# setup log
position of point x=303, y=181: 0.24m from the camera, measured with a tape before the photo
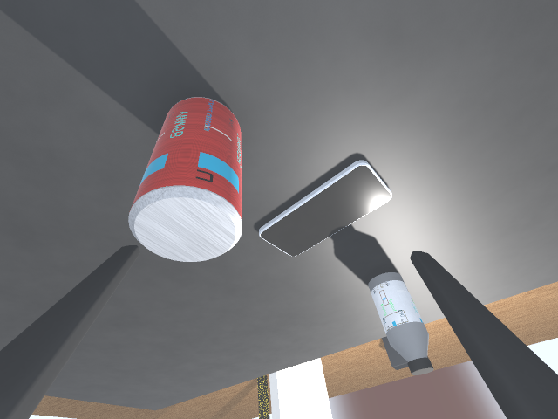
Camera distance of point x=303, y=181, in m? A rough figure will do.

0.24m

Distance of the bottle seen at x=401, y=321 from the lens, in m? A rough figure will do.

Approx. 0.32m

